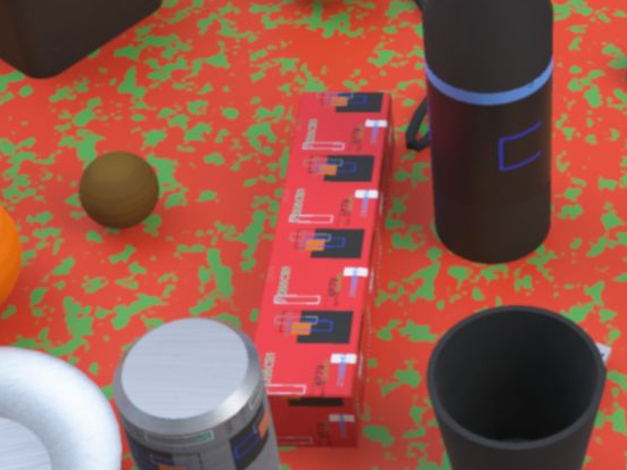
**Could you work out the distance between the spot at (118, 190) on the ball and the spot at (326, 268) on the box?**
12 cm

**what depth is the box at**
71 cm

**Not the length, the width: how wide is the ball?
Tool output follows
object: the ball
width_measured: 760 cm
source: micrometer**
That 760 cm doesn't fit this picture. I'd estimate 4 cm.

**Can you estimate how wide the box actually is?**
5 cm

